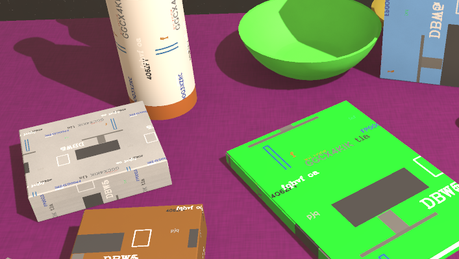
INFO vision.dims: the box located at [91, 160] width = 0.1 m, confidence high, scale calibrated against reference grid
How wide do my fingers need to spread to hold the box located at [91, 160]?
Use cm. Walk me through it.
Real span = 10.0 cm (given)
There's nothing to calculate: the width is 10.0 cm.
